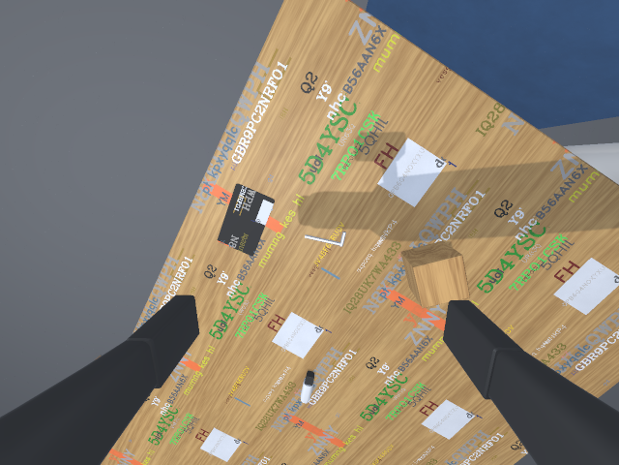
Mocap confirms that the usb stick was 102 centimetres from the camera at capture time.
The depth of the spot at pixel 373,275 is 34.5 centimetres.
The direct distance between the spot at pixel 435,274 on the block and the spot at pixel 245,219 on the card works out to 24.1 centimetres.
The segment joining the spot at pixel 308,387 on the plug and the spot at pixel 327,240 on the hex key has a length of 22.9 centimetres.
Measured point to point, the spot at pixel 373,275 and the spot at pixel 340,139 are 18.2 centimetres apart.
